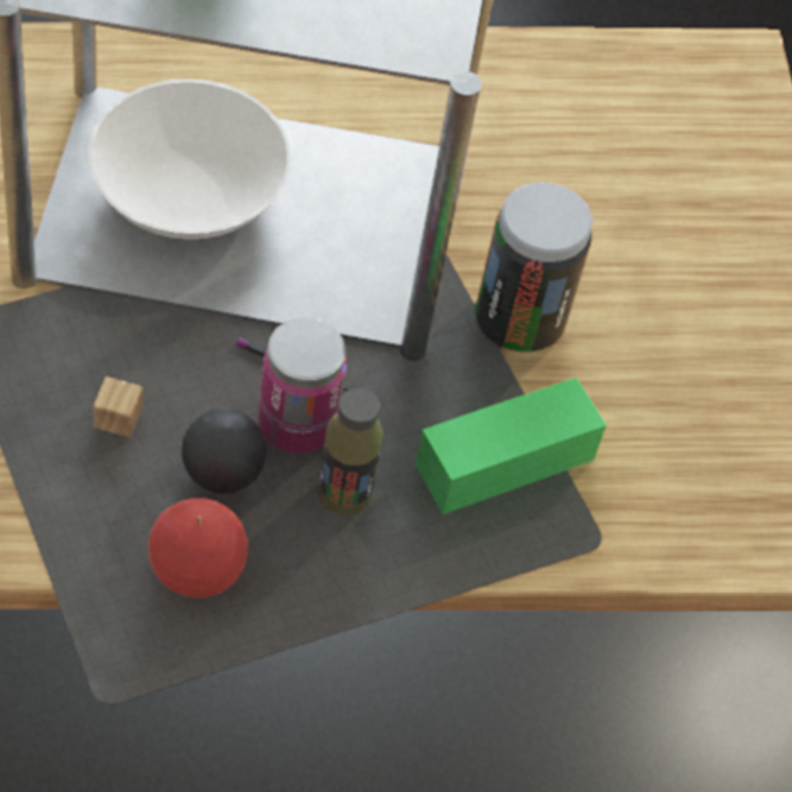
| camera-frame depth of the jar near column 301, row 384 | 1.5 m |
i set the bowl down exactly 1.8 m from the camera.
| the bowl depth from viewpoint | 1.8 m |
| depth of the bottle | 1.5 m |
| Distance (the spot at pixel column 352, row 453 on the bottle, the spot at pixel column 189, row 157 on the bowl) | 0.4 m |
